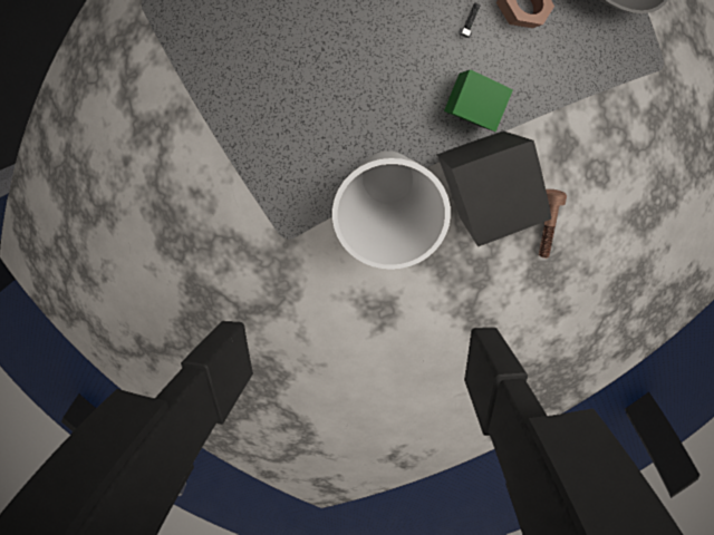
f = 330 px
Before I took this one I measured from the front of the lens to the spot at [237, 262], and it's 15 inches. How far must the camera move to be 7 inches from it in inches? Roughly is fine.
8 inches
